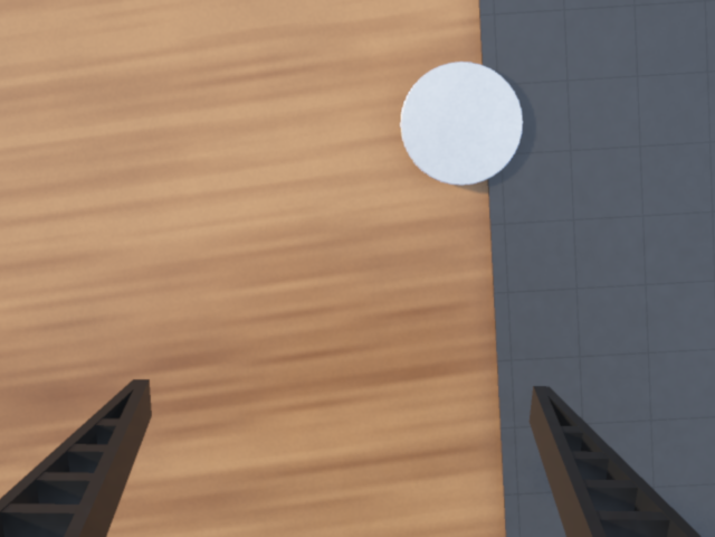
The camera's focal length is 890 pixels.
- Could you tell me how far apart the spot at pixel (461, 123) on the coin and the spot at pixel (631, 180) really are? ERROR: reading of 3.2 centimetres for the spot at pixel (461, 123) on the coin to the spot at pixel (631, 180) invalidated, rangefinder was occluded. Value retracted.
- ~3.8 centimetres
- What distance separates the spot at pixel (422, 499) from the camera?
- ~19.8 centimetres
